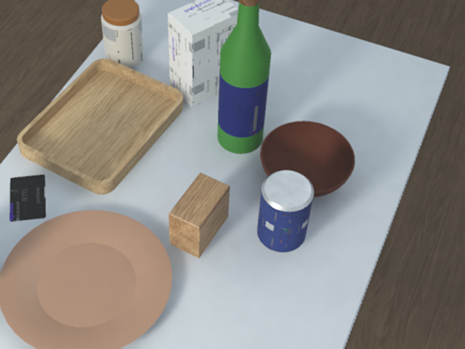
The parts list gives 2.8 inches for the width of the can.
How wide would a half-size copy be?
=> 1.4 inches
